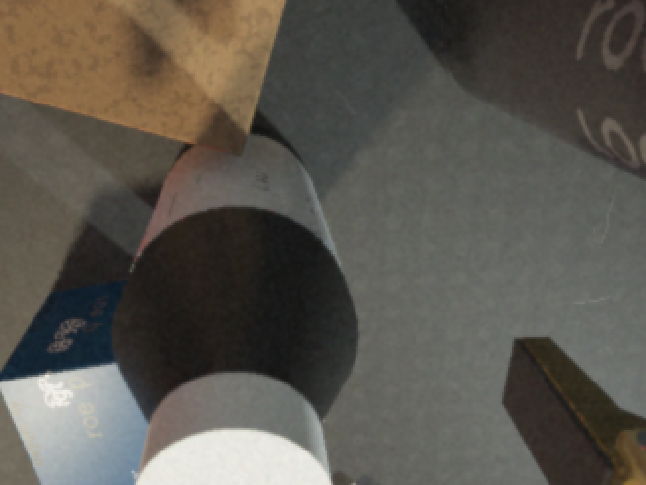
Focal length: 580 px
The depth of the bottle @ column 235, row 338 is 99 mm.
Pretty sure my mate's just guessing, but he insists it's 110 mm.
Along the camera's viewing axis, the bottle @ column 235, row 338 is 99 mm out.
